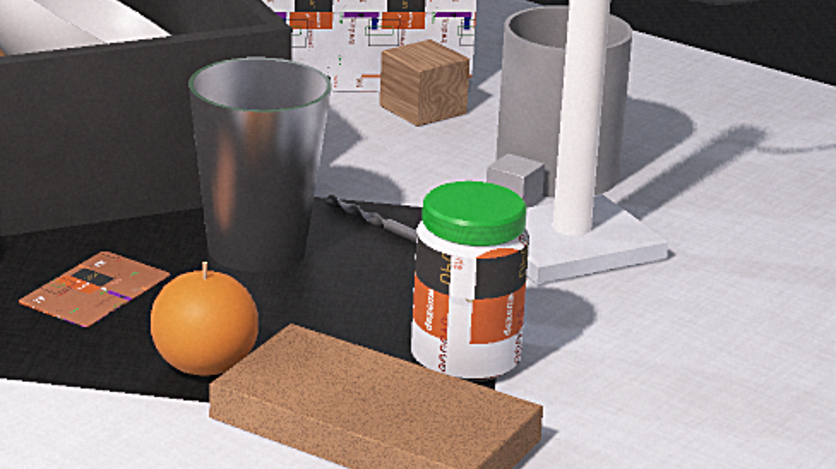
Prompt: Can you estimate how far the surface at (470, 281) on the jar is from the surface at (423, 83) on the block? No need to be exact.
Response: 0.4 m

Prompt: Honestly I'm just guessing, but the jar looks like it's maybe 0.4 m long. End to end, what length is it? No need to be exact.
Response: 0.1 m

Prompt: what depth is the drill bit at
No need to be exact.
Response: 1.4 m

